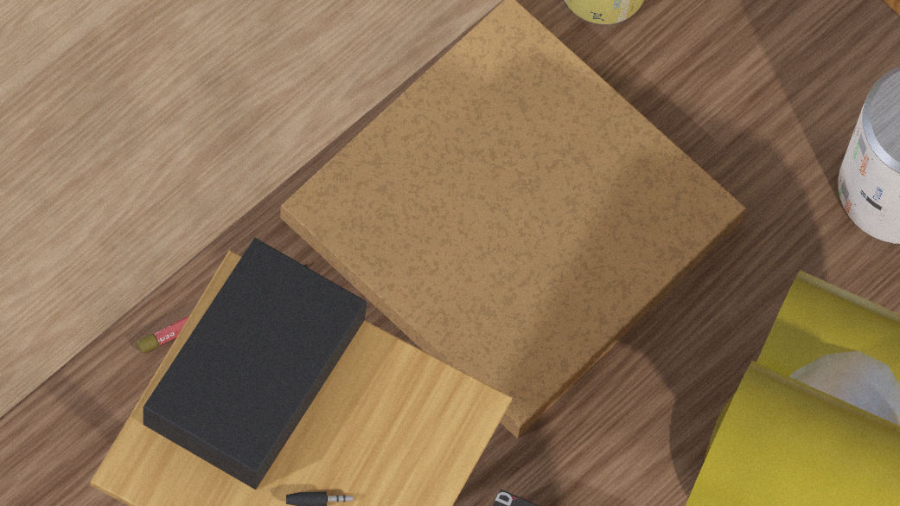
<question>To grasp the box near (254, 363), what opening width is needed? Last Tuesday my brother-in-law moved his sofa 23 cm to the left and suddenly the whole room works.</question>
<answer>7 cm</answer>
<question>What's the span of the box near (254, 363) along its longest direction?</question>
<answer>12 cm</answer>
